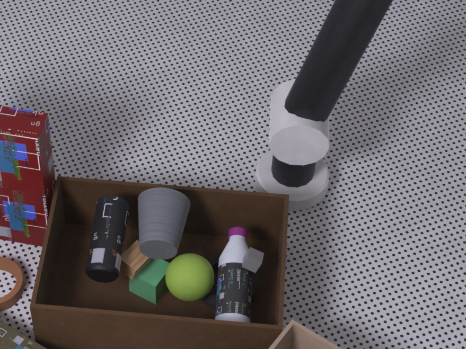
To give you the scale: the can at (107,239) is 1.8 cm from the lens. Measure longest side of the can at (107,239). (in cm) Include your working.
1.8 cm can't be right, so I'll go by the picture.
Depth ≈ 181.3 cm
Edges: (100, 281), (114, 195)
Span in pixels = √((114 - 100)² + (281 - 195)²) = 87 px
Focal length ≈ 1150 px
Physical span = depth × span in pixels / focal length = 181.3 × 87 / 1150 = 13.7 cm
